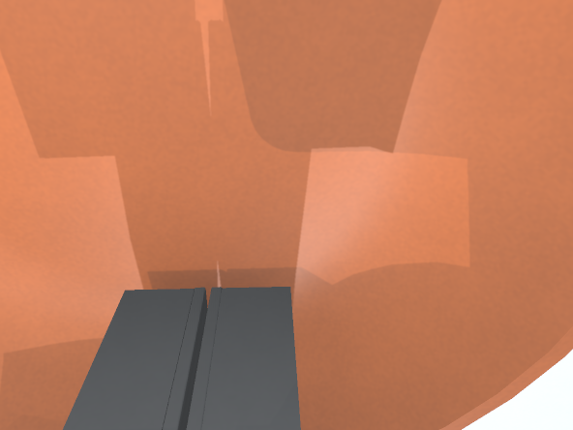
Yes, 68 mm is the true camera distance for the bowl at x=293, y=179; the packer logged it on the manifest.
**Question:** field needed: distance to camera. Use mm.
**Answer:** 68 mm

